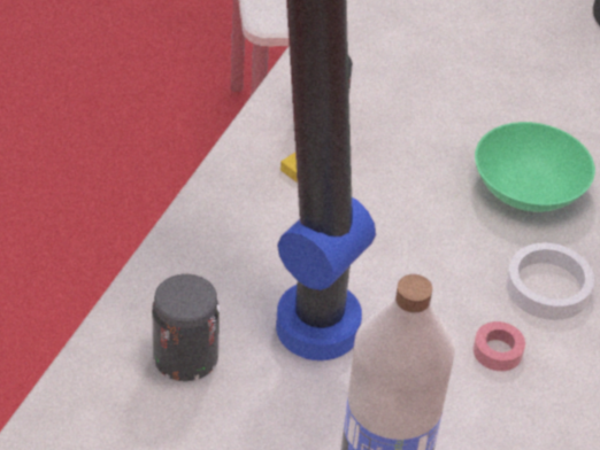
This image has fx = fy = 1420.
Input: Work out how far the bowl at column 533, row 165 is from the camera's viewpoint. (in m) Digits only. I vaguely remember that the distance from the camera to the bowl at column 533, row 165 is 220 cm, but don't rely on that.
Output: 1.75
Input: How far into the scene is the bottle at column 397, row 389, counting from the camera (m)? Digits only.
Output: 1.22
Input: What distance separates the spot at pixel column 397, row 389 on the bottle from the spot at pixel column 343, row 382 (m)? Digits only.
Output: 0.29
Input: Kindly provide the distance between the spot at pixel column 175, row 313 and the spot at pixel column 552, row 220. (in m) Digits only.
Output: 0.51
